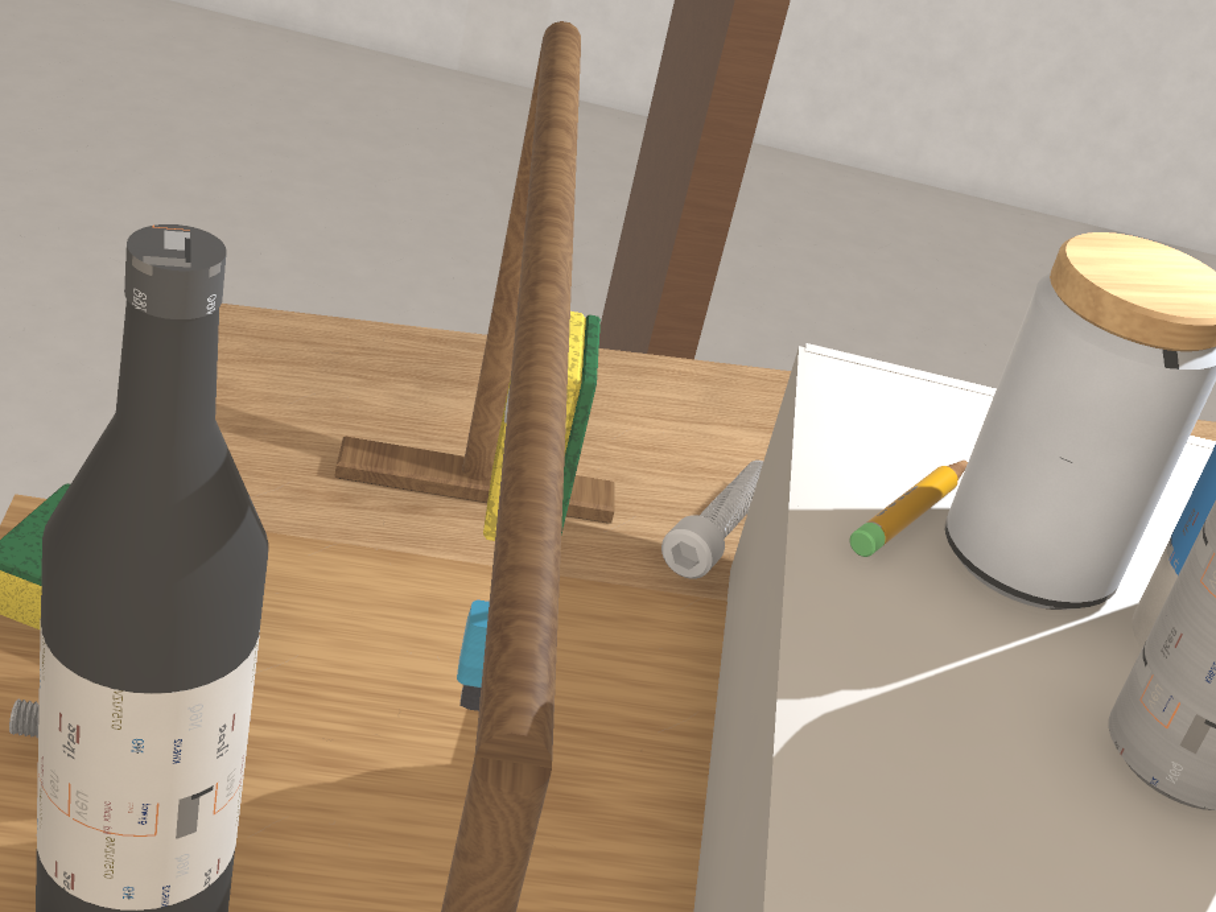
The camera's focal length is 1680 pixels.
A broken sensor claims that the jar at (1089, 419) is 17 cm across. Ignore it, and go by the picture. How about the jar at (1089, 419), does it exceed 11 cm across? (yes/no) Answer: No
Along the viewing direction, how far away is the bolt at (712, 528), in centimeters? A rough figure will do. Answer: About 94 cm
